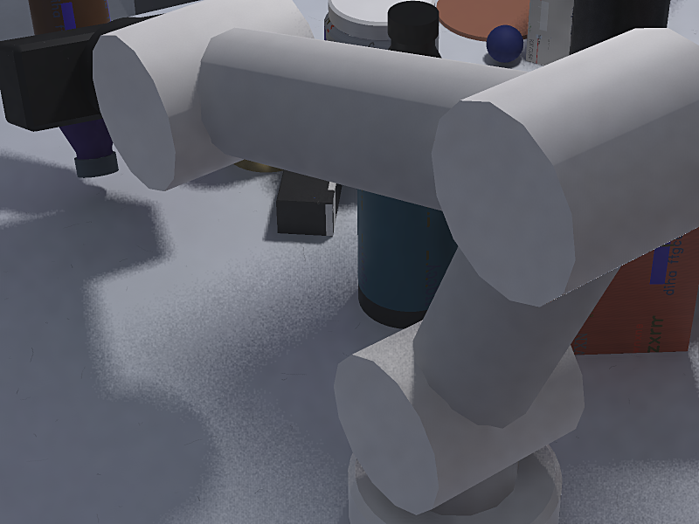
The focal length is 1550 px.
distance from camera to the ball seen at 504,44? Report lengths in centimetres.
125 centimetres.
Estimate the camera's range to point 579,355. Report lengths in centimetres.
99 centimetres.
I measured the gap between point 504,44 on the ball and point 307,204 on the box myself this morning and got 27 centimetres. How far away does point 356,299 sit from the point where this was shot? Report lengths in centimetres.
103 centimetres.
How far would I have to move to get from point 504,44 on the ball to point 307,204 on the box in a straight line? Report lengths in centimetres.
27 centimetres.
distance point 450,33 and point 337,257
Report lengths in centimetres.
32 centimetres.
